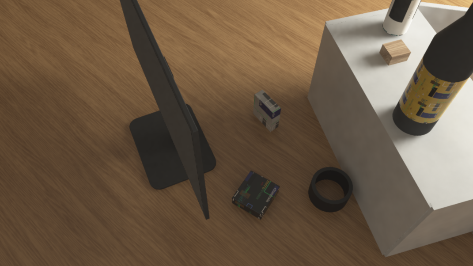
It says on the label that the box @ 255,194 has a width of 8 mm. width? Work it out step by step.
8 mm can't be right, so I'll go by the picture.
Depth ≈ 95.9 cm
Endpoints: (240, 185), (270, 203)
Apparent span = √((270 - 240)² + (203 - 185)²) = 35 px
Focal length ≈ 420 px
True span = depth × apparent span / focal length = 95.9 × 35 / 420 = 8.0 cm
